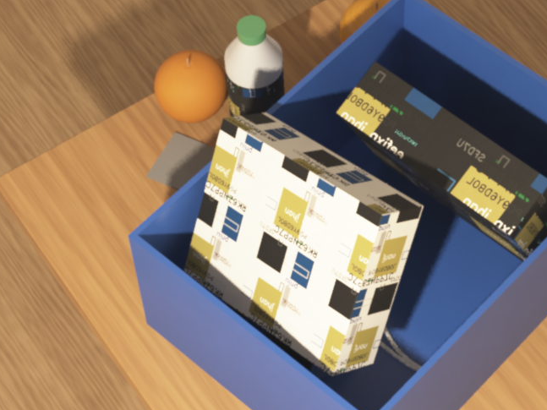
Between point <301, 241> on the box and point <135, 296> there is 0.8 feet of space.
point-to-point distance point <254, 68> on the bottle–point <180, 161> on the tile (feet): 0.4
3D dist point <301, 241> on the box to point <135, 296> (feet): 0.8
